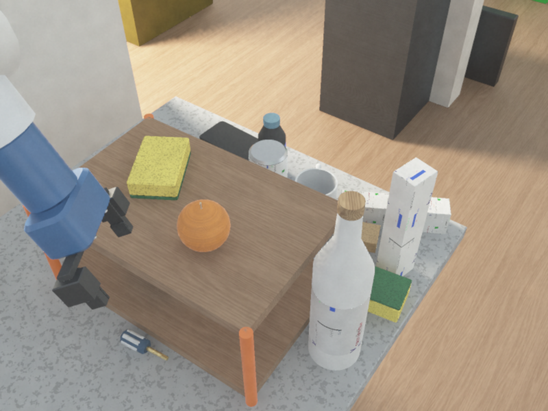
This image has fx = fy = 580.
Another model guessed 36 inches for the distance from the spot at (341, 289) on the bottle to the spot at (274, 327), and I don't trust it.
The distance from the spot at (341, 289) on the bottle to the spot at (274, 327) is 7.8 inches.
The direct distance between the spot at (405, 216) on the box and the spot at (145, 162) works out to 14.9 inches.
